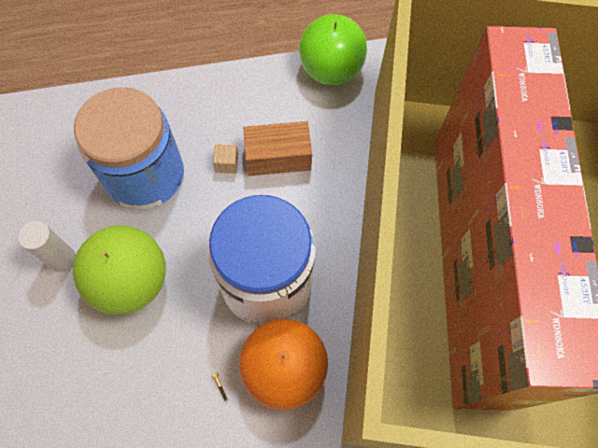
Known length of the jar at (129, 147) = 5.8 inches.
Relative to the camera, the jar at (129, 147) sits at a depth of 23.8 inches.
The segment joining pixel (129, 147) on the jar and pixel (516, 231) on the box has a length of 15.4 inches.
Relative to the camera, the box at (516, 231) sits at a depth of 18.4 inches.
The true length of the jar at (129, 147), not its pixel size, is 5.8 inches.
